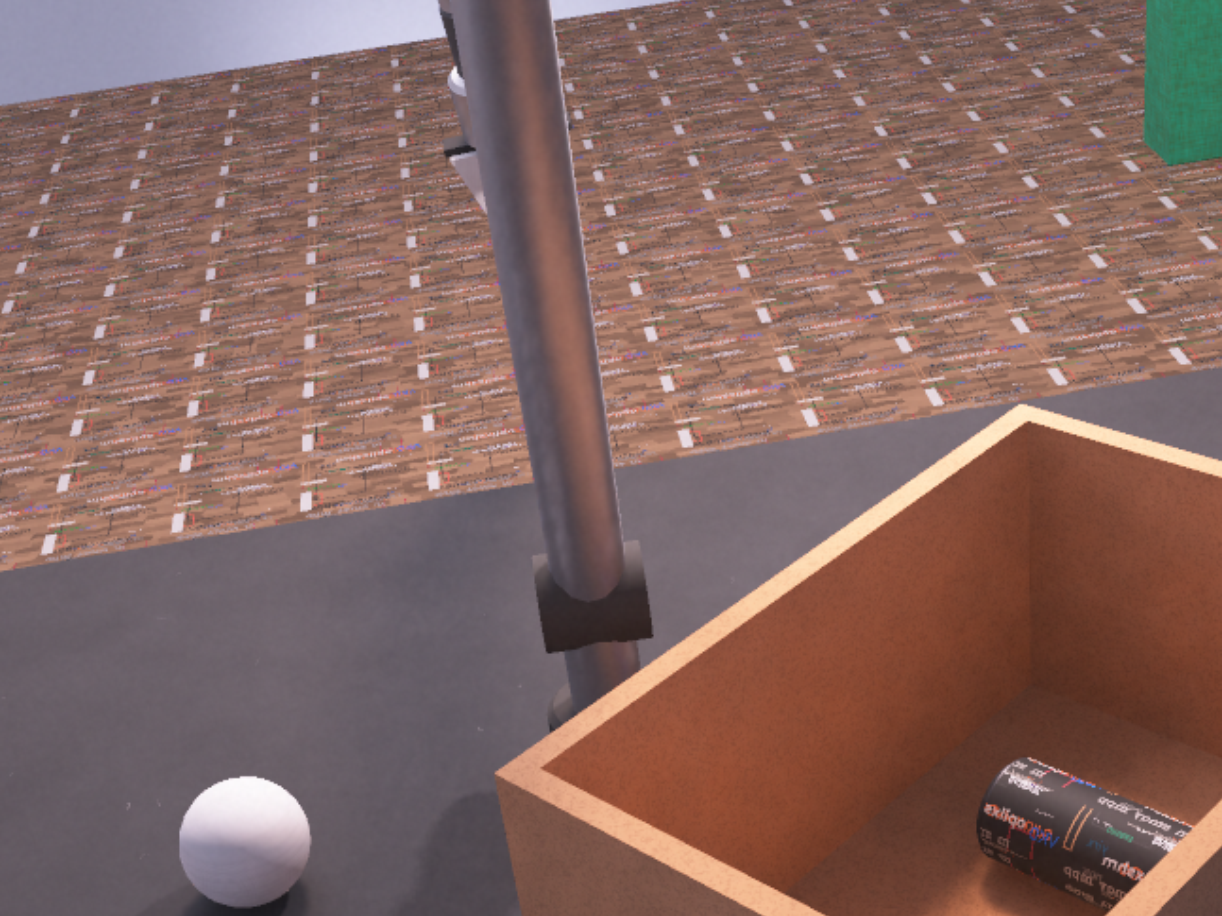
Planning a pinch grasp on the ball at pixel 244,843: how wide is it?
2.5in

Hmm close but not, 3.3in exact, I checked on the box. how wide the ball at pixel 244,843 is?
3.3in

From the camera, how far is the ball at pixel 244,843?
51.5in

